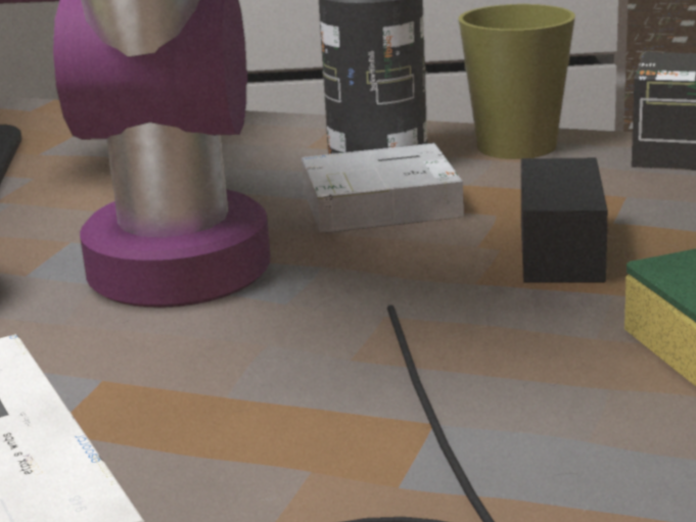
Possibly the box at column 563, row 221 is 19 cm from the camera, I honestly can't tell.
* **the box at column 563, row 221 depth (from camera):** 70 cm.
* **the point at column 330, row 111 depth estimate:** 88 cm.
